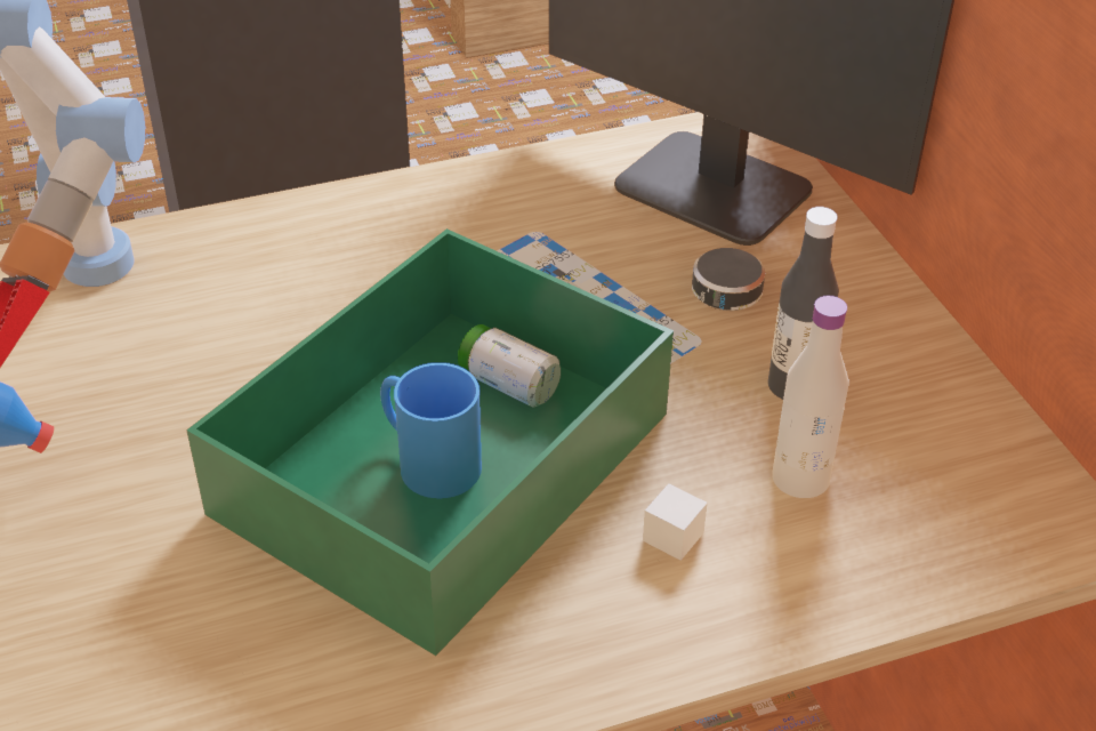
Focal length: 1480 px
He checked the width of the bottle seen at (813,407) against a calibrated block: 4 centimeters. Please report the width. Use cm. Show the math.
True size = 4.0 cm (your figure)
No estimate is needed, so the answer is 4.0 cm.
